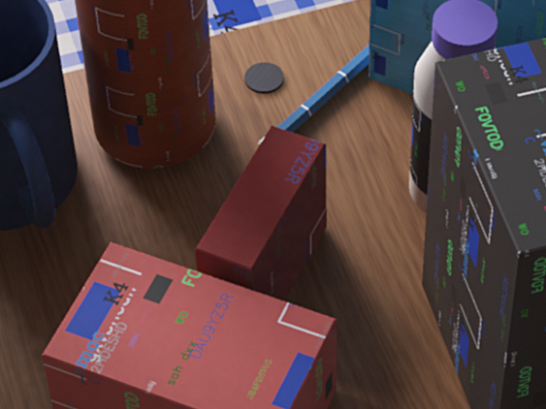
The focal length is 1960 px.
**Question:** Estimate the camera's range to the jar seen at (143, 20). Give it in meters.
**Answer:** 0.926

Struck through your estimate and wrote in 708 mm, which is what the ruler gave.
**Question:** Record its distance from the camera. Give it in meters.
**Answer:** 0.708

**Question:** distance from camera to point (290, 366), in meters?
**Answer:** 0.666

